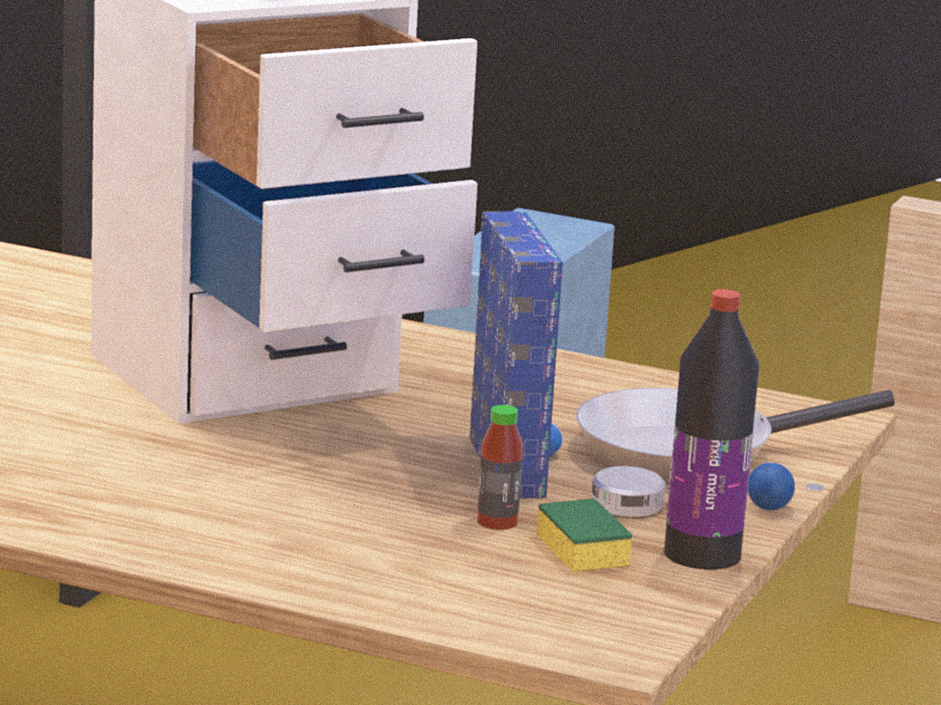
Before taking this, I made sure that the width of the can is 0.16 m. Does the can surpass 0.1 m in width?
Yep.
